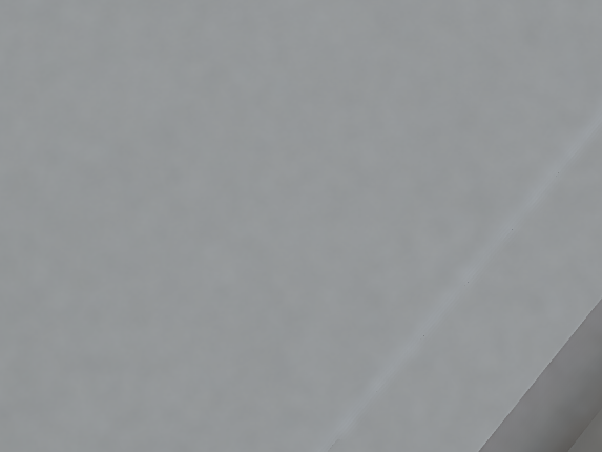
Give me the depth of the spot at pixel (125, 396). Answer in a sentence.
The range from the camera to the spot at pixel (125, 396) is 0.229 metres.

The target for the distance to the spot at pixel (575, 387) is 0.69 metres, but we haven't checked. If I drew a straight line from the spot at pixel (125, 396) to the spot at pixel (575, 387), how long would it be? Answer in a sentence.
Between the spot at pixel (125, 396) and the spot at pixel (575, 387), the distance is 0.117 metres.

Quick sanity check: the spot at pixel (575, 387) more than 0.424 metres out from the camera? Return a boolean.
false

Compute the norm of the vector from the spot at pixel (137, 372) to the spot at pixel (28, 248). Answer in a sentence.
A string stretched from the spot at pixel (137, 372) to the spot at pixel (28, 248) would measure 0.021 metres.

